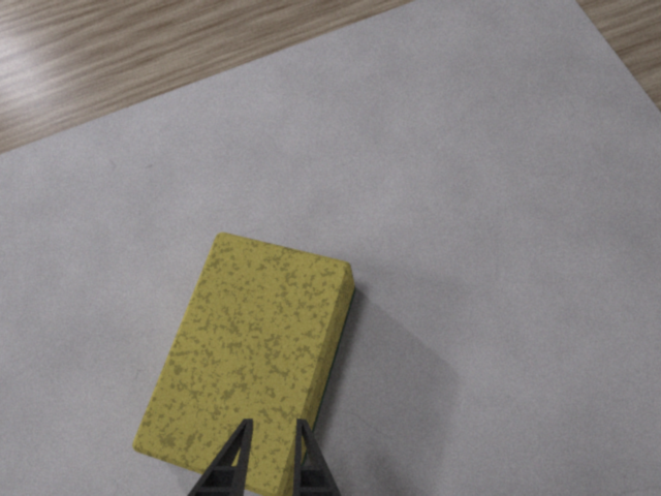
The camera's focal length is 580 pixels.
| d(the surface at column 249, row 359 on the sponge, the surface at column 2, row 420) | 13.4 cm. |
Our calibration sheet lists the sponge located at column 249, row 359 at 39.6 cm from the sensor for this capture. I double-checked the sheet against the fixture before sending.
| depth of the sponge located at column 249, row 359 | 39.6 cm. |
